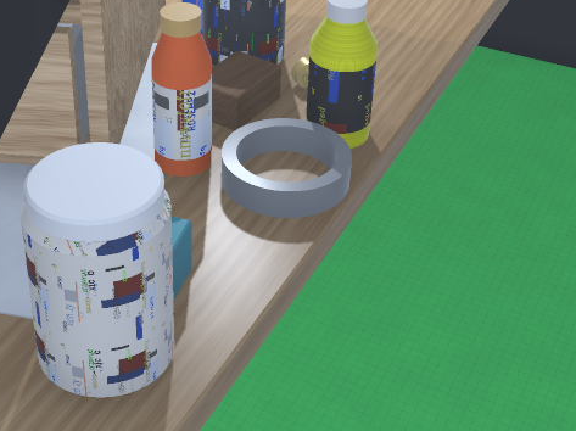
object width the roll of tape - 0.09 m
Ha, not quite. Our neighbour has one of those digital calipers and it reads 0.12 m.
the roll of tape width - 0.12 m
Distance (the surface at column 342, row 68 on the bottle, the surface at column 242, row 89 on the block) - 0.12 m
